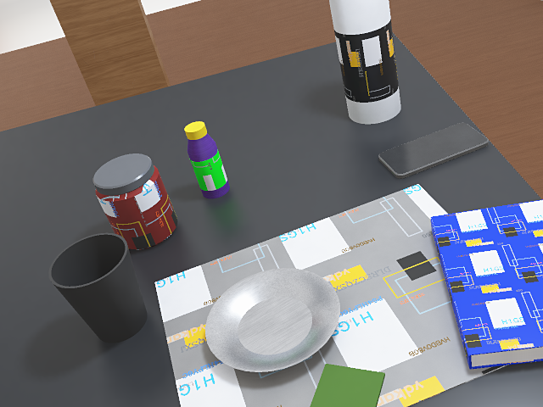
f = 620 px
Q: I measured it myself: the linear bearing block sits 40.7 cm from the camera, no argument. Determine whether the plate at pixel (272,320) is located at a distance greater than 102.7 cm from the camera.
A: no
